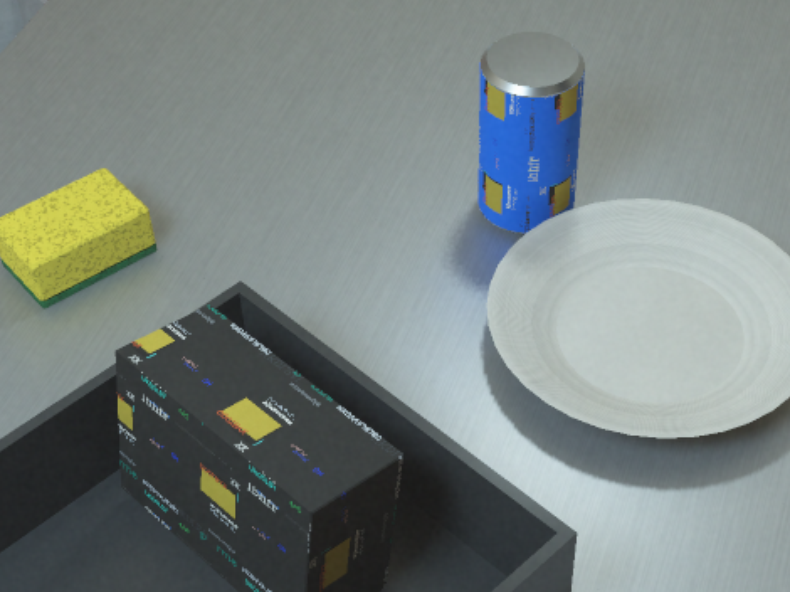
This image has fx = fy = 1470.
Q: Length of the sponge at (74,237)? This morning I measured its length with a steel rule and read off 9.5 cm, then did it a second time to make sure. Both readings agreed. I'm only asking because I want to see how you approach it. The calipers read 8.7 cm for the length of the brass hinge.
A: 9.5 cm
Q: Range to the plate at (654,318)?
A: about 93.8 cm
